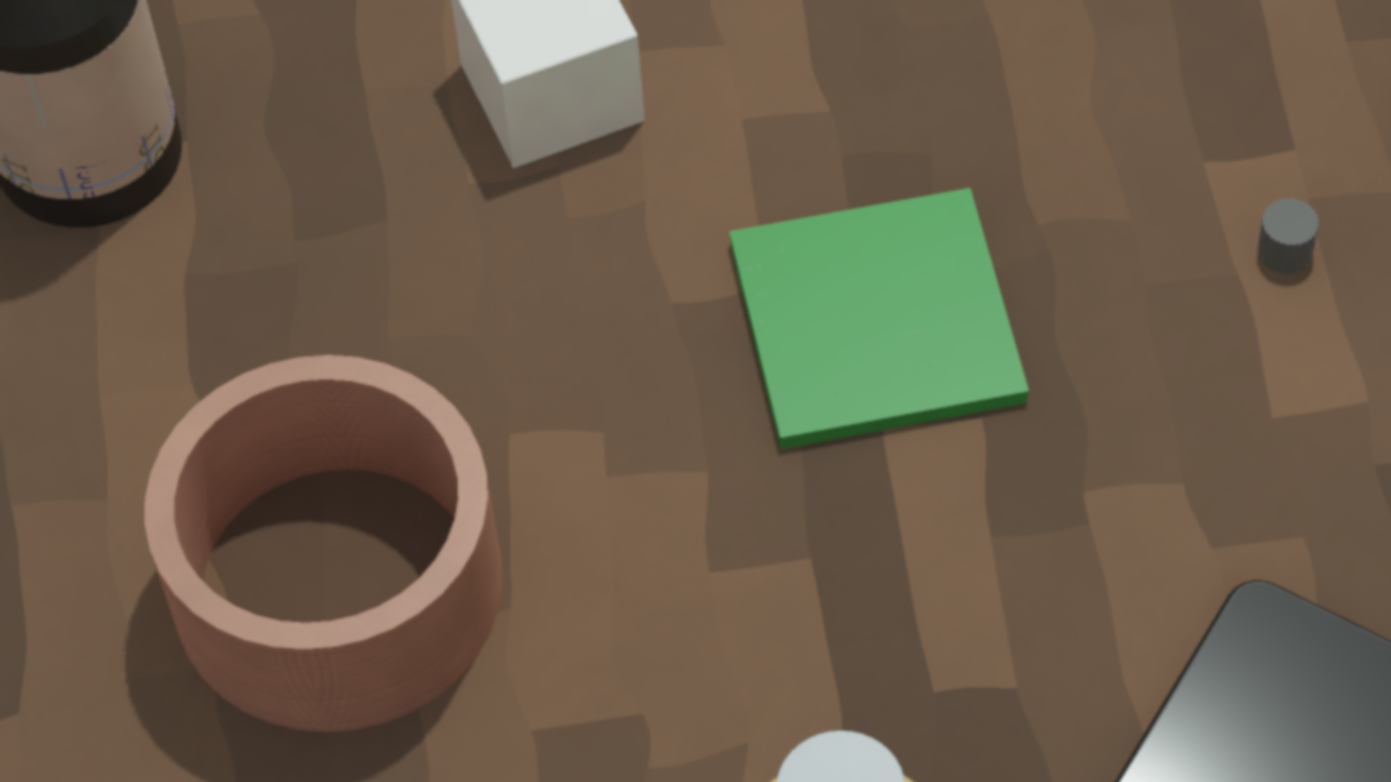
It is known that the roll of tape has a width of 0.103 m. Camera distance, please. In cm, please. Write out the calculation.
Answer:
True size ≈ 10.3 cm (given)
Edges: (161, 580), (492, 506)
Apparent size = √((492 − 161)² + (580 − 506)²) = 339 px
Focal length ≈ 3660 px
Depth = focal length × true size / apparent size = 3660 × 10.3 / 339 = 111.2 cm
